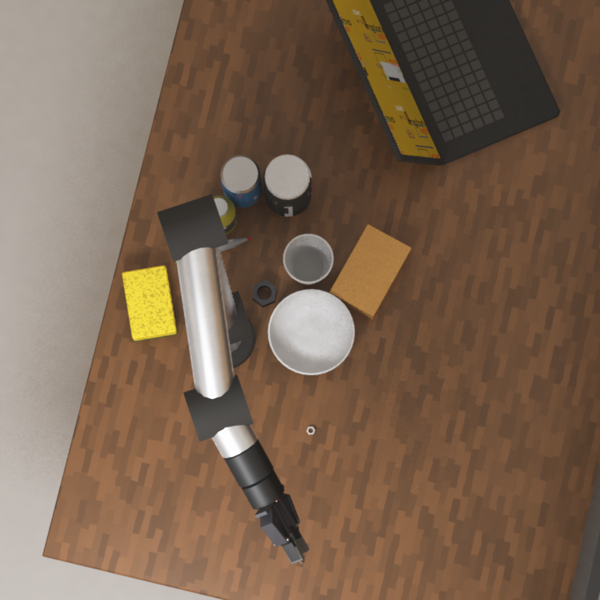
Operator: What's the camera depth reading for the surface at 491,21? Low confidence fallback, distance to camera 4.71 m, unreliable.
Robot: 4.17 m, roughly.
